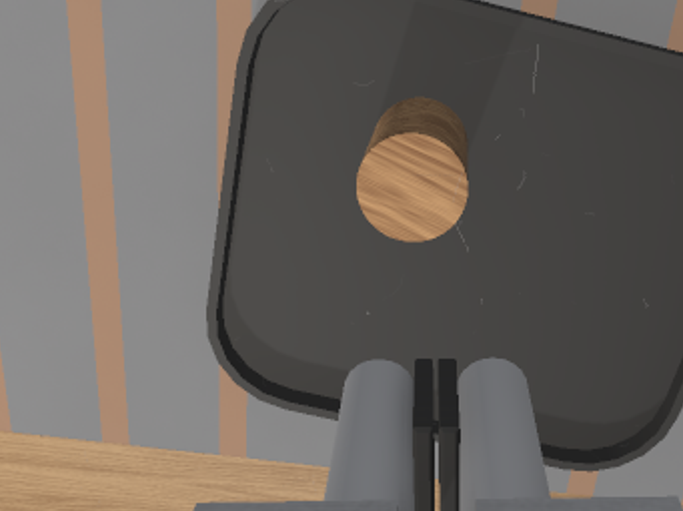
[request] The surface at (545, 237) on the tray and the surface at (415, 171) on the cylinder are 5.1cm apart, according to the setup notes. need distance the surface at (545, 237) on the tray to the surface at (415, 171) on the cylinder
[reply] Taking depth into account, the surface at (545, 237) on the tray and the surface at (415, 171) on the cylinder are 5.1cm apart.
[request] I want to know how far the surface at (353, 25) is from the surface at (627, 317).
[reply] Measured point to point, the surface at (353, 25) and the surface at (627, 317) are 9.6cm apart.
